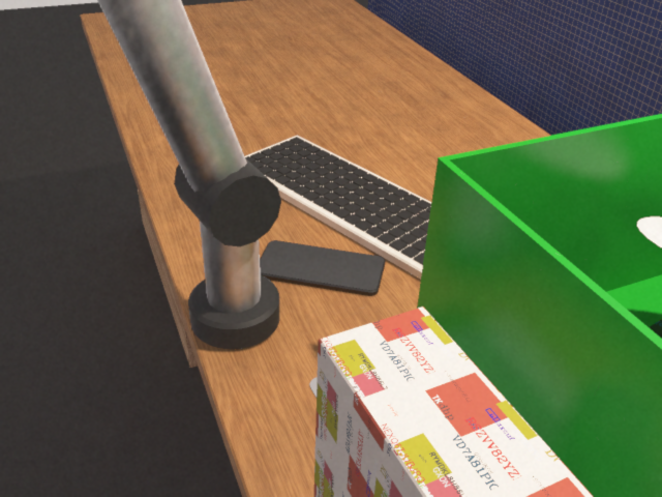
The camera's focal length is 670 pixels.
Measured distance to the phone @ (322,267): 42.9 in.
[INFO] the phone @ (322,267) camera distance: 42.9 in
